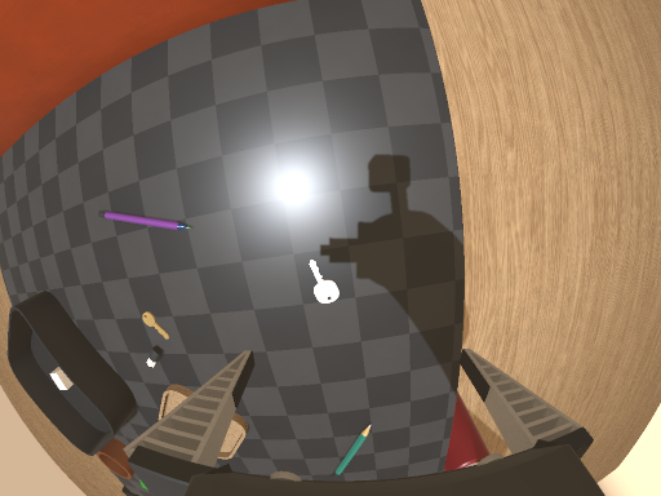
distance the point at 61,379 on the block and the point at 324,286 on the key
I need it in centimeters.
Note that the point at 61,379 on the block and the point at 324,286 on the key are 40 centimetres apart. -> 40
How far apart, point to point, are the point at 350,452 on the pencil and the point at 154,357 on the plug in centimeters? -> 23.7
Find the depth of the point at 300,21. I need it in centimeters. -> 17.1
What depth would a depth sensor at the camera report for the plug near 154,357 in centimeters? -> 23
